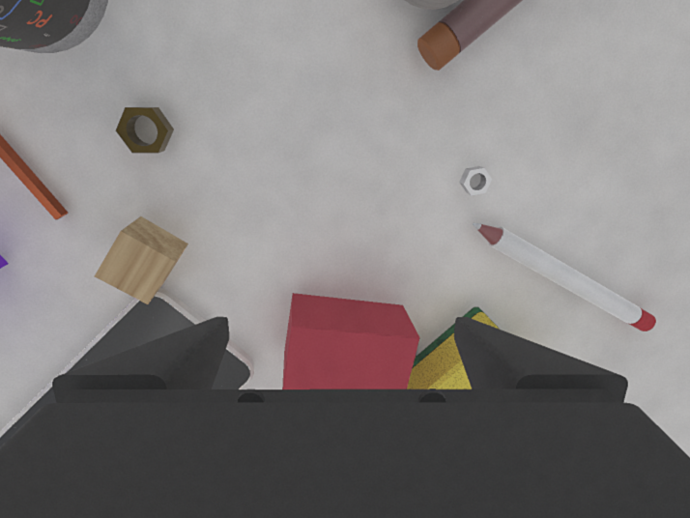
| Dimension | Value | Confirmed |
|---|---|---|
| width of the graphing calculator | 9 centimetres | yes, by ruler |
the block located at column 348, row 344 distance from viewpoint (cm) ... 20.4
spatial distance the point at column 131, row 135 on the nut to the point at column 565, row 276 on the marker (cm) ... 23
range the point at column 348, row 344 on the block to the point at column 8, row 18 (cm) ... 17.3
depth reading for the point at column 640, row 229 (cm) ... 24
